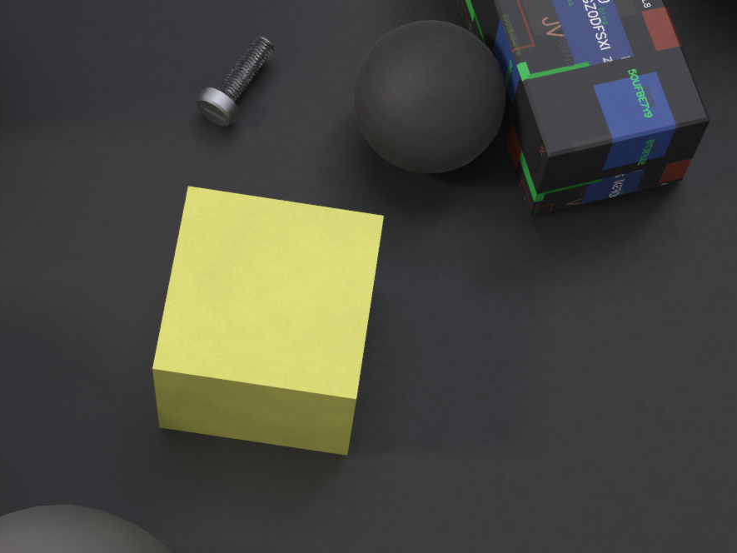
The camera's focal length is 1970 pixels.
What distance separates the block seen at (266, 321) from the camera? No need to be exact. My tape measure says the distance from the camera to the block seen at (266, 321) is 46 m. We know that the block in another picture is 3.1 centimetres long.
I think there's been a mix-up: it looks like 46 centimetres, not 46 m.
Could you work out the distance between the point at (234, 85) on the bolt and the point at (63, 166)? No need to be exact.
5 centimetres
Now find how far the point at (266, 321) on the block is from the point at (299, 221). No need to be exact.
3 centimetres
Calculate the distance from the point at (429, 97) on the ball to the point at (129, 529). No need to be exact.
14 centimetres
